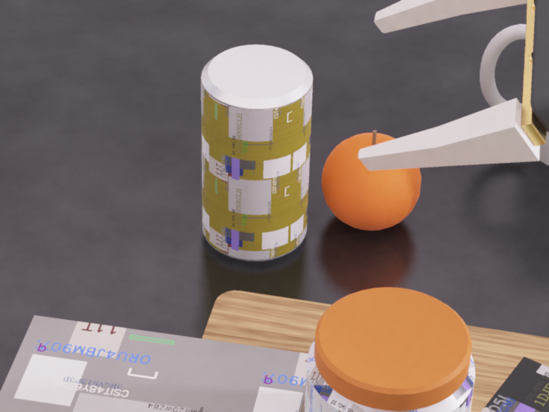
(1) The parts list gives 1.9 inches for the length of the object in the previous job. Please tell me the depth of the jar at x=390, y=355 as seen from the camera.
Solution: 31.5 inches.
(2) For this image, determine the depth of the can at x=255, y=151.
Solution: 37.9 inches.
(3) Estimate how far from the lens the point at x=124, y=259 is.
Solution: 40.2 inches.
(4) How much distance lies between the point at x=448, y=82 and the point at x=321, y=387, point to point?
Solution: 16.8 inches.
